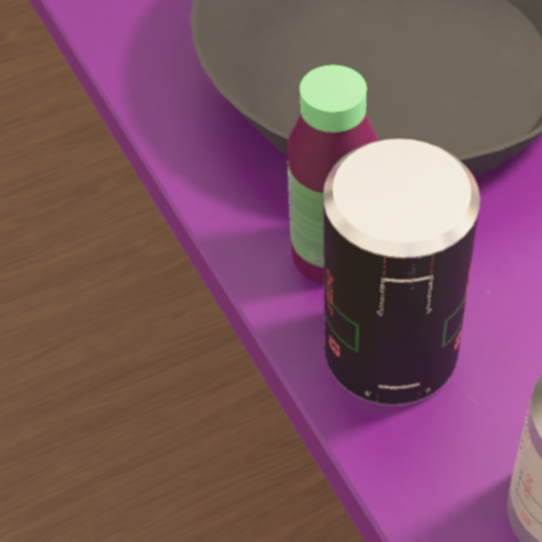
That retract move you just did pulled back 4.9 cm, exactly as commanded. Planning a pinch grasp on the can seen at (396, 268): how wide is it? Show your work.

Depth ~ 53.6 cm
Endpoints: (324, 272), (470, 272)
Span in the image = 470 - 324 = 146 px
Focal length ~ 1230 px
Physical span = depth * span in the image / focal length = 53.6 * 146 / 1230 = 6.4 cm
